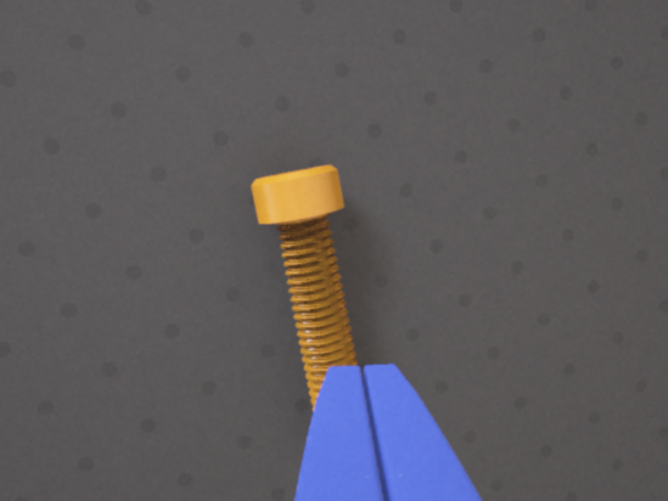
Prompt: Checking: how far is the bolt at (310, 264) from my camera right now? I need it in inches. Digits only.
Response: 8

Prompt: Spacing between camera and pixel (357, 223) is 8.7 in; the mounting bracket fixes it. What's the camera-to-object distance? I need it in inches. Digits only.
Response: 8.7

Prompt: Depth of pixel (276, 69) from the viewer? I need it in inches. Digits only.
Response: 8.2

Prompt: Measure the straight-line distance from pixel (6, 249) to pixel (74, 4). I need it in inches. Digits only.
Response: 3.4

